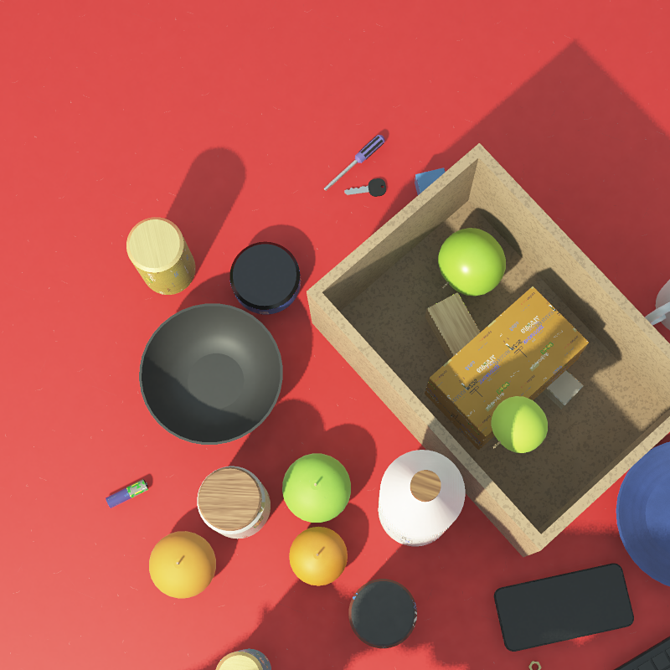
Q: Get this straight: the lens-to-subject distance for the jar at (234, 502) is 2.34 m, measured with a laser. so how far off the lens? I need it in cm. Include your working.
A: Depth ≈ 234.0 cm (as stated)
There's nothing to calculate: the depth is 234.0 cm.
